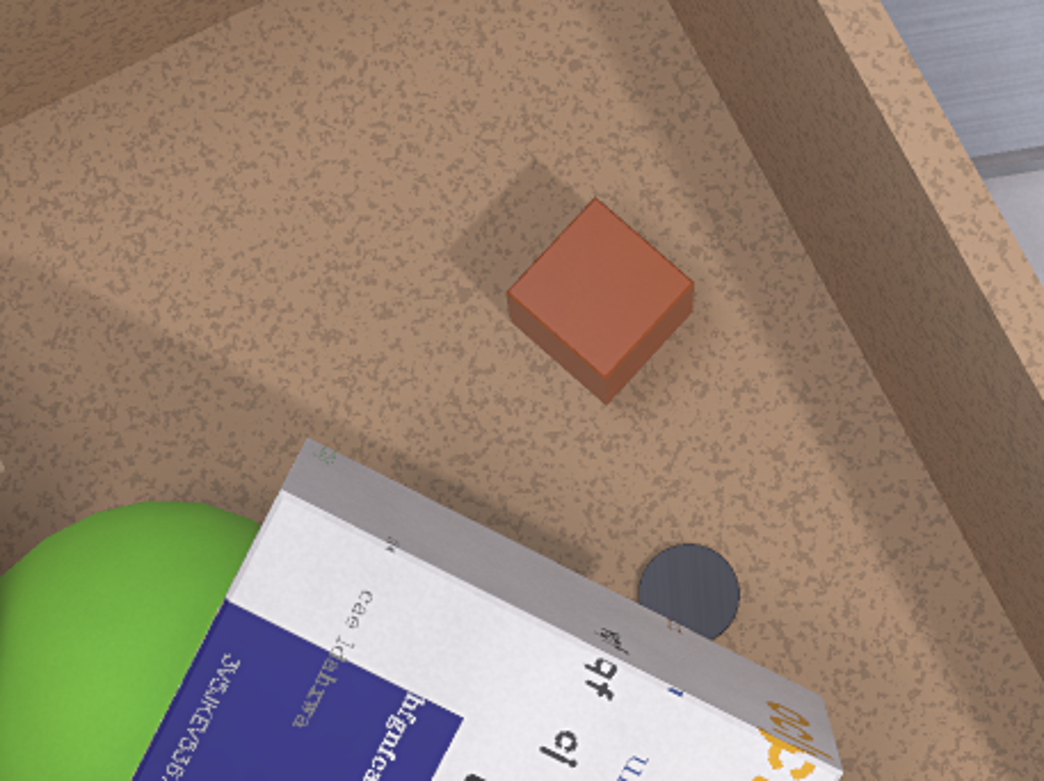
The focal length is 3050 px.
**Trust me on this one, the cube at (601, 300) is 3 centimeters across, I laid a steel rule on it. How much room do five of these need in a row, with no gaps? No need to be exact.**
15 centimeters

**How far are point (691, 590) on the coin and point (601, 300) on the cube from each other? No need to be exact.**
Around 6 centimeters

